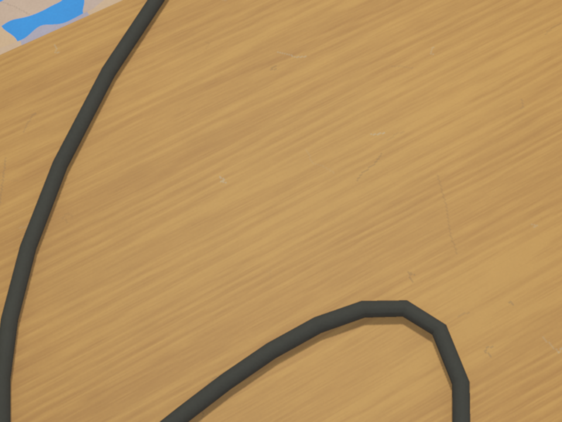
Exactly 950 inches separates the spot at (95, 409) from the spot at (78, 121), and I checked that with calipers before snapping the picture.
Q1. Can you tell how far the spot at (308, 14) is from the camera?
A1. 14.7 inches.

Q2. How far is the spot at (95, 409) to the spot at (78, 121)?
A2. That 950 inches doesn't fit this picture. I'd estimate 3.7 inches.

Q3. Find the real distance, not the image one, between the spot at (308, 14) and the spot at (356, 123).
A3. 1.8 inches.

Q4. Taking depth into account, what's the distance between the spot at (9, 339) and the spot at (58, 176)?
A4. 2.1 inches.

